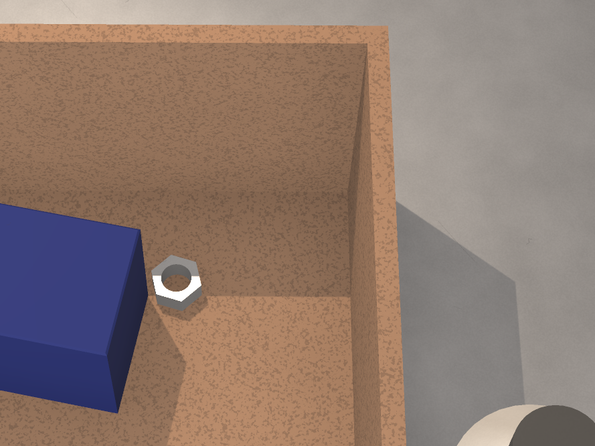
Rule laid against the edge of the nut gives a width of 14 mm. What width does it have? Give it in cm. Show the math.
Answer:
True span ≈ 1.4 cm (from the question)
Answer: 1.4 cm
